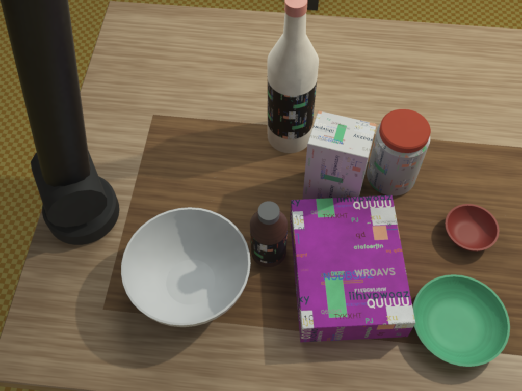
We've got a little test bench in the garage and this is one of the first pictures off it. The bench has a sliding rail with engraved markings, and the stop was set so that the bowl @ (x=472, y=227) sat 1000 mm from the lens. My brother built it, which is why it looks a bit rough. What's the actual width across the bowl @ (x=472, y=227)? 79 mm
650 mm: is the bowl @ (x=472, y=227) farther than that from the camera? Yes
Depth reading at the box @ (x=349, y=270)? The camera is 905 mm from the box @ (x=349, y=270).
